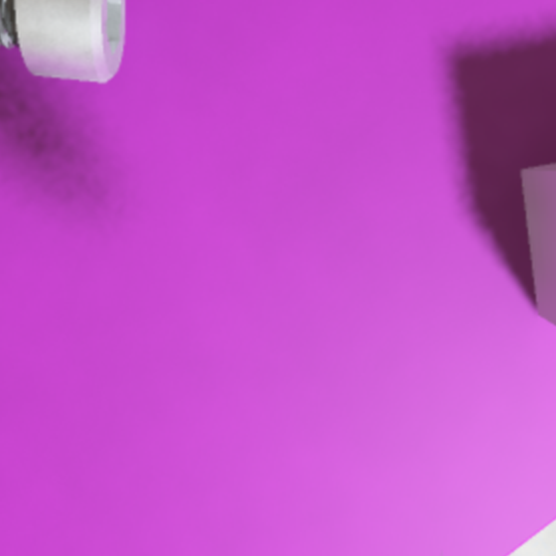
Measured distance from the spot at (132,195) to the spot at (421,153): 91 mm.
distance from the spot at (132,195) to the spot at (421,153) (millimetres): 91
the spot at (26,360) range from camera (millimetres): 259
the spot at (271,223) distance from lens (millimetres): 252
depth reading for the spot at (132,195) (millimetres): 251
